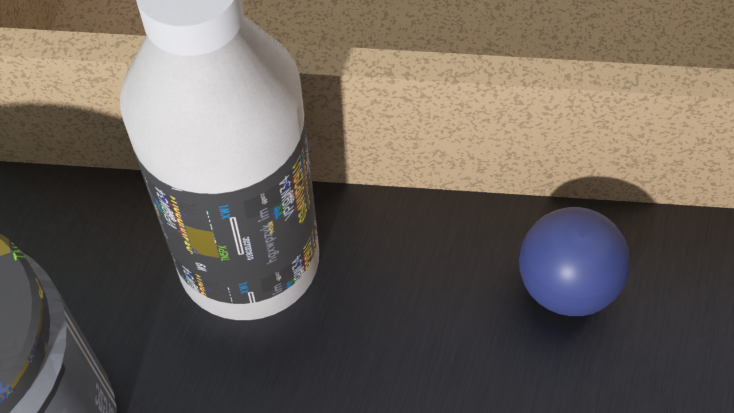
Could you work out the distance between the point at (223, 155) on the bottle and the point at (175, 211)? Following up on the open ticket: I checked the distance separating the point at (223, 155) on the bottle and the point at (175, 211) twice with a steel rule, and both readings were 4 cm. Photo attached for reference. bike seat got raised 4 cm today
4 cm.
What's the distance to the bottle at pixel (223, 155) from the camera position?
31 cm.
